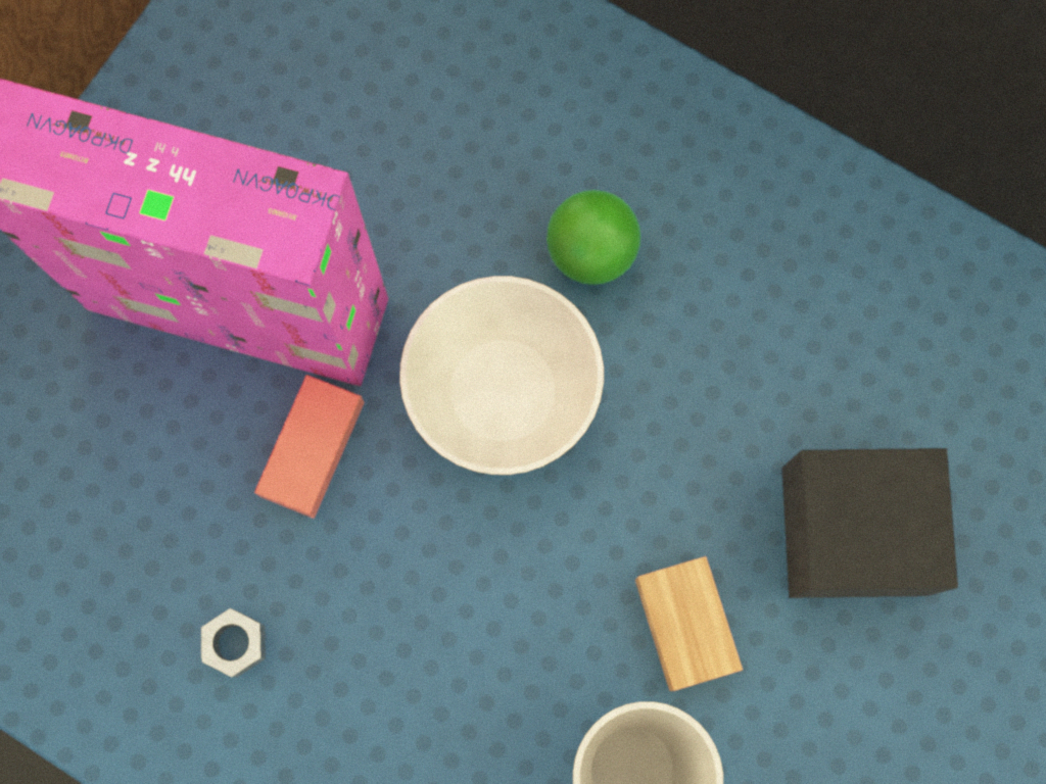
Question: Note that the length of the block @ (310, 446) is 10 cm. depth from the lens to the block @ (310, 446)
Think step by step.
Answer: True span = 10.0 cm (given)
Edges: (284, 505), (335, 387)
Span in pixels = √((335 - 284)² + (505 - 387)²) = 129 px
Focal length ≈ 1400 px
Distance = focal length · true span / span in pixels = 1400 · 10.0 / 129 = 108.5 cm
